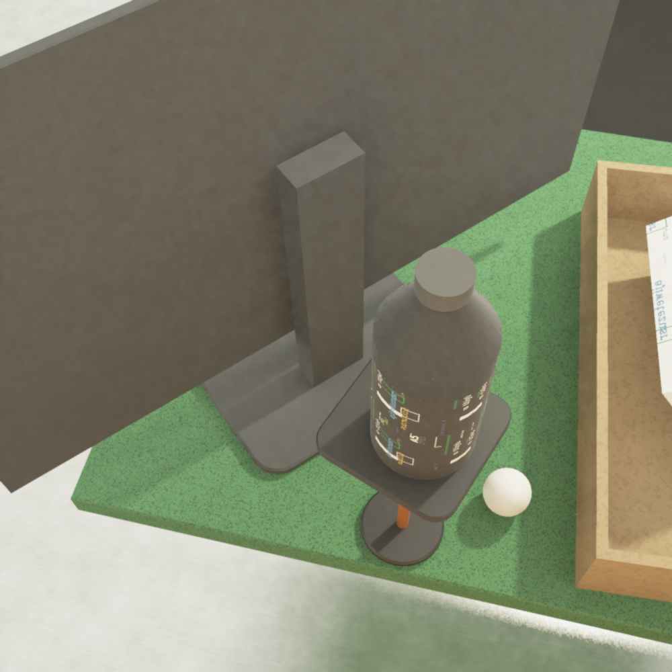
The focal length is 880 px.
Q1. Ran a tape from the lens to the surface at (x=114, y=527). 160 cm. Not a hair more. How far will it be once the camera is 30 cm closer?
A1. 130 cm

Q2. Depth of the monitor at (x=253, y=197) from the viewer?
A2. 60.6 cm

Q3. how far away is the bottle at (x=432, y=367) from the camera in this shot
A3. 45.7 cm

